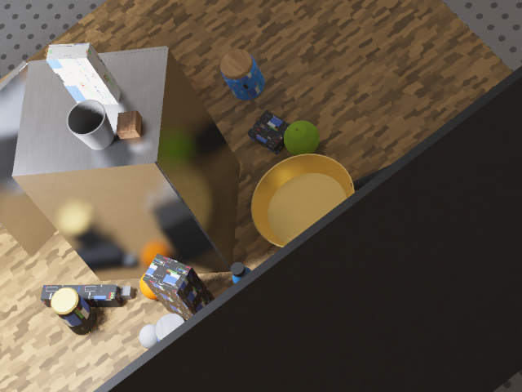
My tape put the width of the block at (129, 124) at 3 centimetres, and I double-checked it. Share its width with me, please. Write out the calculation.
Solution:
Real size = 3.0 cm (as stated)
Answer: 3.0 cm
